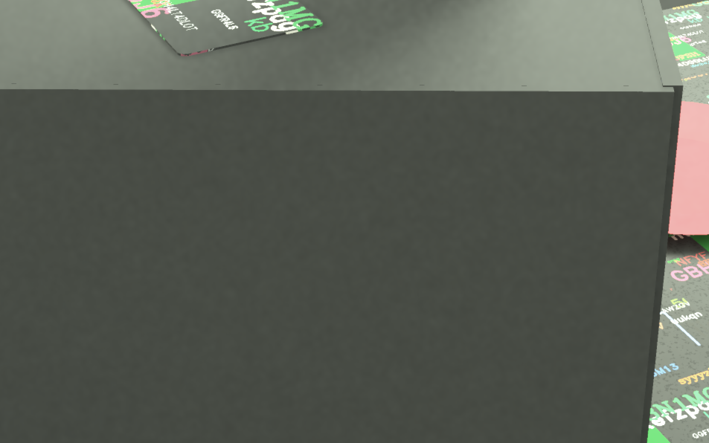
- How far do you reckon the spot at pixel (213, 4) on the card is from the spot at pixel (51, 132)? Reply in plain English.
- Estimated: 84 mm.
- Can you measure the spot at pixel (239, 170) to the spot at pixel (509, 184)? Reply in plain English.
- About 90 mm apart.
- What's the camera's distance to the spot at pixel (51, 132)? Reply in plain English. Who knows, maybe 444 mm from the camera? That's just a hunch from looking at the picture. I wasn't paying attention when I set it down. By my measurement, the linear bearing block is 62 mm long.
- Roughly 436 mm.
